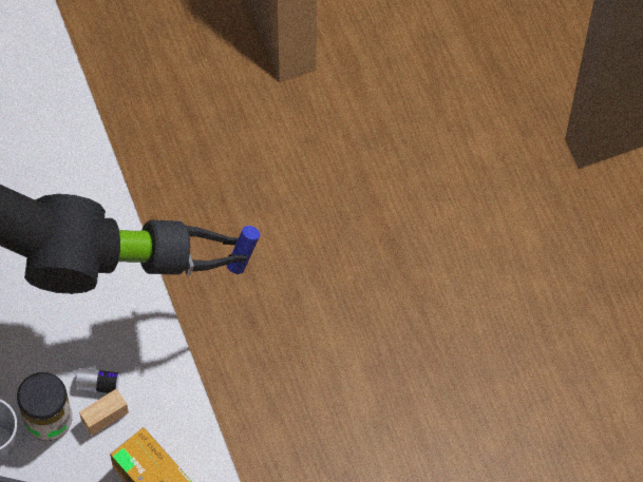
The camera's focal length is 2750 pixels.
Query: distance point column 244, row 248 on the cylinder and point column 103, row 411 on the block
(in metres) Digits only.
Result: 0.33
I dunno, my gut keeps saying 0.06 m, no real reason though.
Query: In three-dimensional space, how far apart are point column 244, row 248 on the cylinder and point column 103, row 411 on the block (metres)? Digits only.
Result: 0.33
